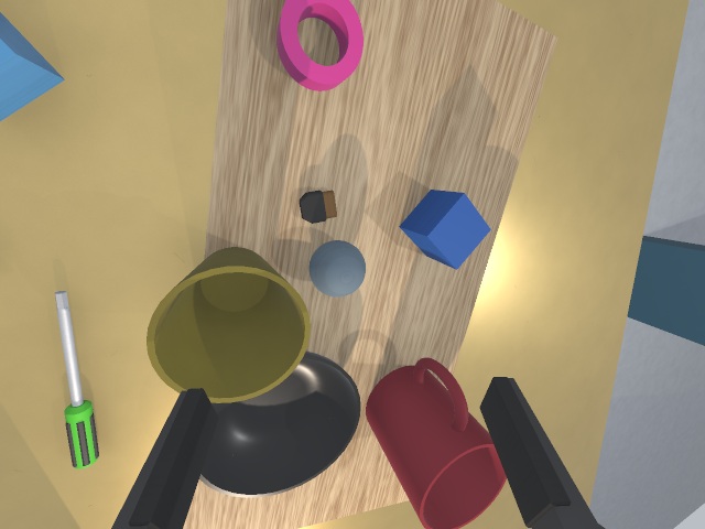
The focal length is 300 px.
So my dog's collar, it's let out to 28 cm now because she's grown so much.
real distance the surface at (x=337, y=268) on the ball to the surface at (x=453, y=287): 14.8 cm
